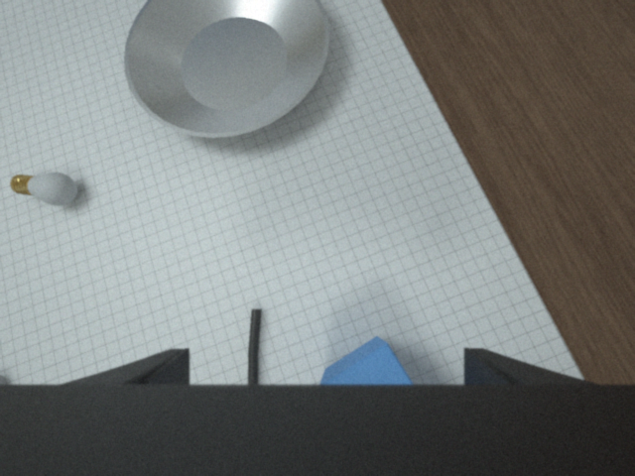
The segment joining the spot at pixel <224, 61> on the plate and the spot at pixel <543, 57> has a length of 48.4 inches.
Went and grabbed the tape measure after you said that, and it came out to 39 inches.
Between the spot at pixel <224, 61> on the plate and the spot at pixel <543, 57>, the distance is 39 inches.
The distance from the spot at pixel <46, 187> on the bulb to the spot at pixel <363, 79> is 7.2 inches.
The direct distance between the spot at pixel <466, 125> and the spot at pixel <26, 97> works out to 34.1 inches.
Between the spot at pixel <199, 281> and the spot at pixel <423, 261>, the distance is 4.6 inches.
